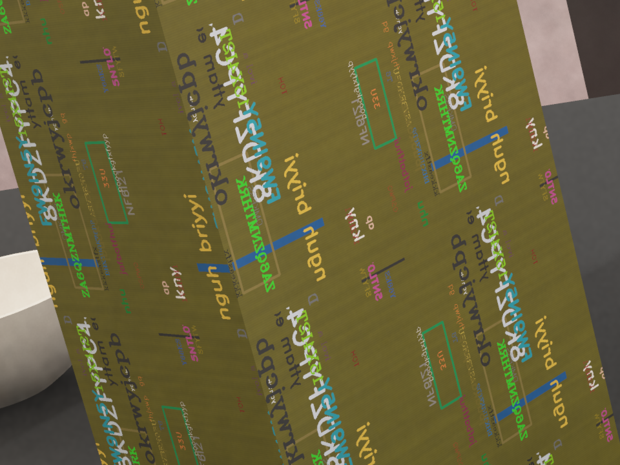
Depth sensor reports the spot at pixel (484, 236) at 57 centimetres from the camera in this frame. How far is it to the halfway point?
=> 28.5 centimetres
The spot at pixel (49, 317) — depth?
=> Around 85.9 centimetres
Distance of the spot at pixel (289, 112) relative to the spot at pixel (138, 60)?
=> Around 4.3 centimetres
